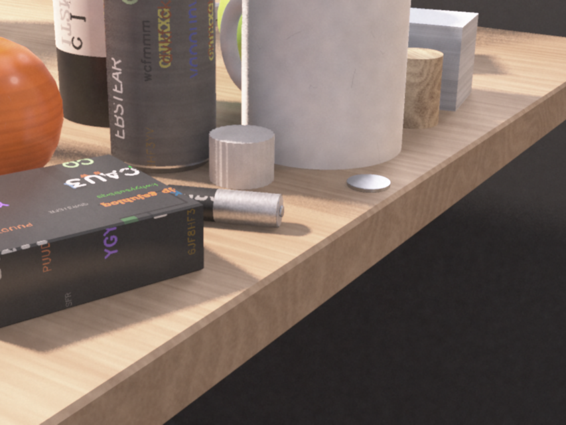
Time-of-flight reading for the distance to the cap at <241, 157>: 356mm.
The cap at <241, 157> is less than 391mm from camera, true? yes
